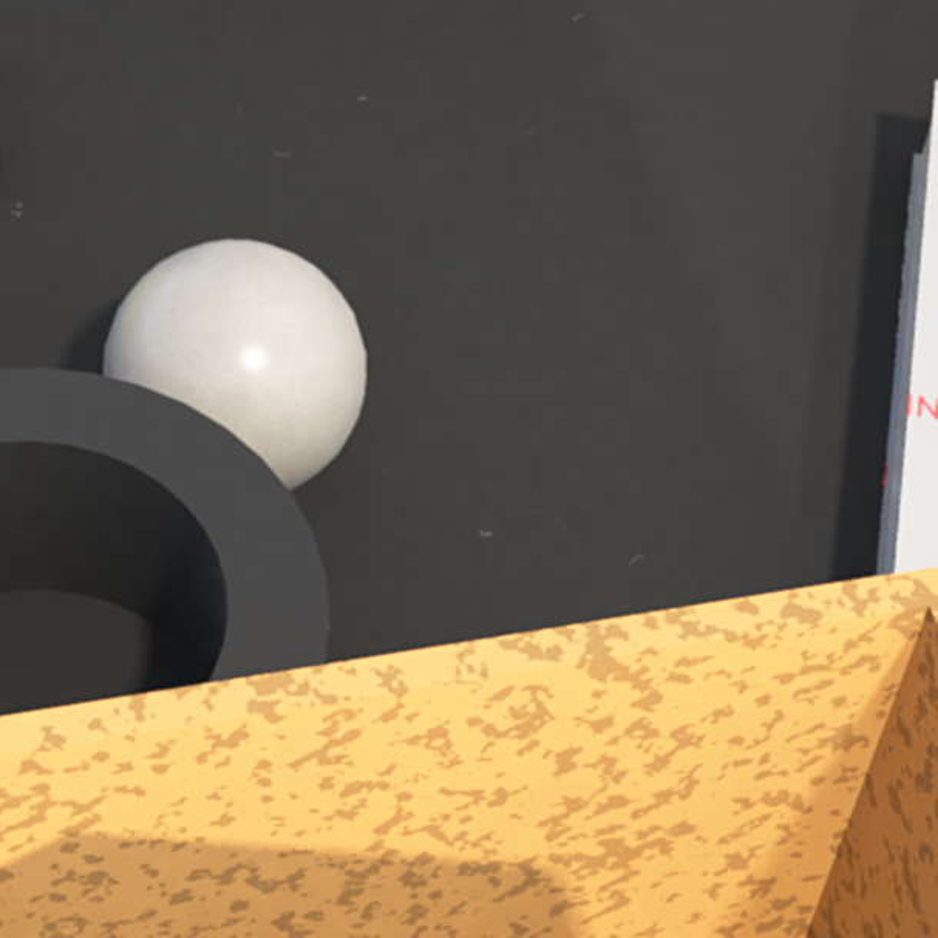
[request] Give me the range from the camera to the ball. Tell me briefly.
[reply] Around 506 millimeters.
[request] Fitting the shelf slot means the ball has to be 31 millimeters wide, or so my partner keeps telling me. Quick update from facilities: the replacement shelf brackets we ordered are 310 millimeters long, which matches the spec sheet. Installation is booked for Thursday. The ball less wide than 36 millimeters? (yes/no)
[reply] no
